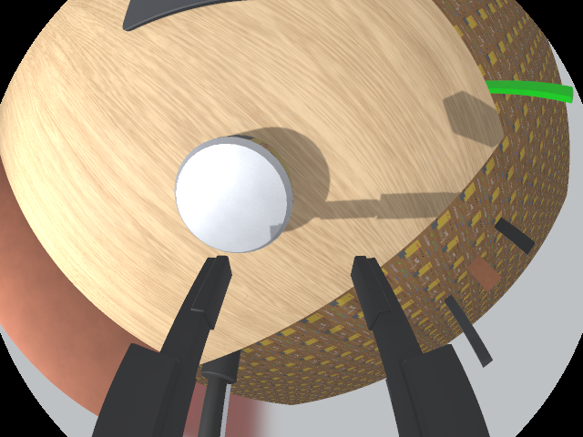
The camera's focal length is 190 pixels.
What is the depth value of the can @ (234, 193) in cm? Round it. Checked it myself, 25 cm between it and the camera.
25 cm
